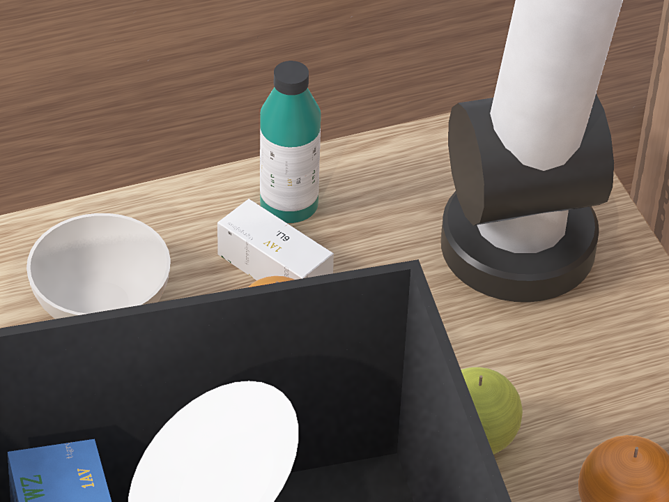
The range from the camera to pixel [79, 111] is 3.1 m.
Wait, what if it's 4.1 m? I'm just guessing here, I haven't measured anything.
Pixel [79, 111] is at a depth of 3.1 m.
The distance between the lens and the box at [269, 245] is 1.86 m.
